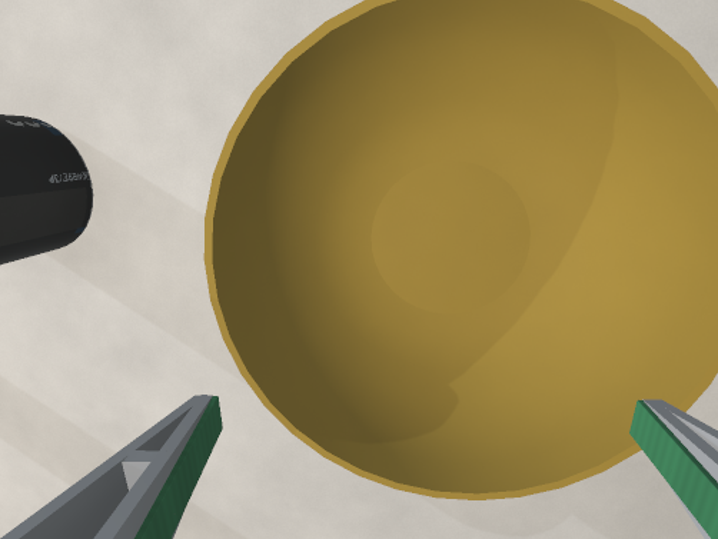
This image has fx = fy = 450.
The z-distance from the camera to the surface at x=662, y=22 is 16.9 cm.
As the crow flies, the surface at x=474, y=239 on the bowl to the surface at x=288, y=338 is 9.1 cm.
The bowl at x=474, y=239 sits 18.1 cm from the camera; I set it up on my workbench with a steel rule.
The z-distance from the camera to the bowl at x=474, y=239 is 18.1 cm.
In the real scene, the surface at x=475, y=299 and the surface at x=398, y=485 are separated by 7.8 cm, point to point.
